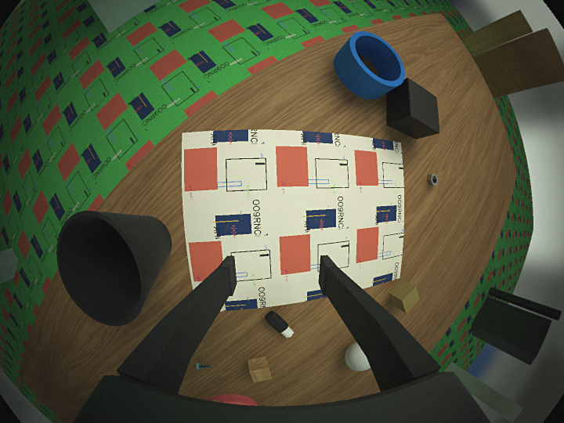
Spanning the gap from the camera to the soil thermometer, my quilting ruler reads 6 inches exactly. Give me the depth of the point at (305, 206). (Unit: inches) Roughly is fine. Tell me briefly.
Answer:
Roughly 9 inches.
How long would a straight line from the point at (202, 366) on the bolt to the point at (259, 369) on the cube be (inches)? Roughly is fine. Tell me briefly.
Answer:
Around 3 inches, point to point.
